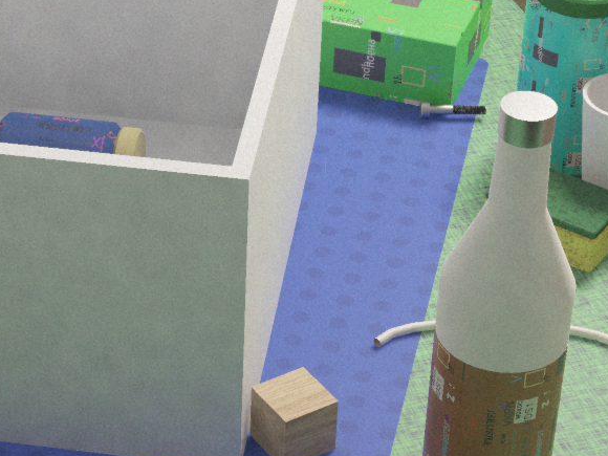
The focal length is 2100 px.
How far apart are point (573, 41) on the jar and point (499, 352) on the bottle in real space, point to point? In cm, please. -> 43.2 centimeters
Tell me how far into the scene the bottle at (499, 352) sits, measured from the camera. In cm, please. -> 116.4 centimeters
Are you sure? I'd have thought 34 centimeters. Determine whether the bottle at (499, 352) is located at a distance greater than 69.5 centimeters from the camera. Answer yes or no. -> yes
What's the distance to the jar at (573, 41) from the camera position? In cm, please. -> 153.5 centimeters
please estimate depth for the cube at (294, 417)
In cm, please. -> 130.3 centimeters
